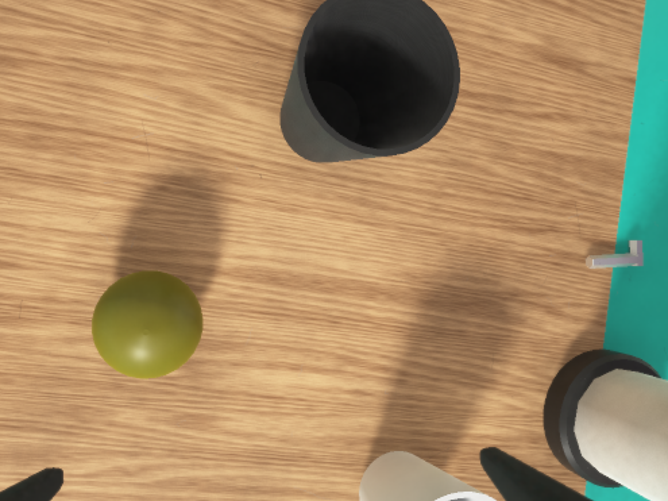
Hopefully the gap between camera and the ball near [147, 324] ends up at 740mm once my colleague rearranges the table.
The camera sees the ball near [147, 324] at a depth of 269mm.
